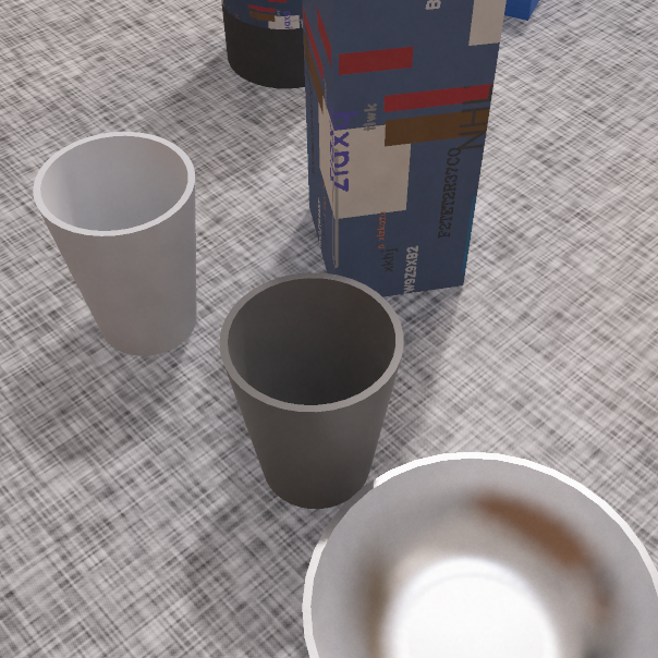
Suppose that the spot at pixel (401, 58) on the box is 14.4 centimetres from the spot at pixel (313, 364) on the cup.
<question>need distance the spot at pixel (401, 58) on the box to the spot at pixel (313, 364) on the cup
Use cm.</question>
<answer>The stated value is 14.4 centimeters.</answer>
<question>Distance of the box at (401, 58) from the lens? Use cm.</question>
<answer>41.9 centimeters from the camera.</answer>
